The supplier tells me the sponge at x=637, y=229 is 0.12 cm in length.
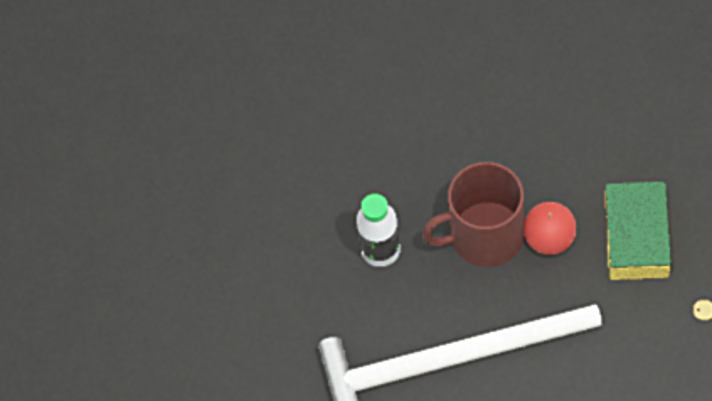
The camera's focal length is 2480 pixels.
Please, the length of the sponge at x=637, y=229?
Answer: About 0.12 metres, going by the photo. Is 0.12 cm a typo?
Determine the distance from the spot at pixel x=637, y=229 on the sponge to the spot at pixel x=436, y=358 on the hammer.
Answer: 0.29 metres
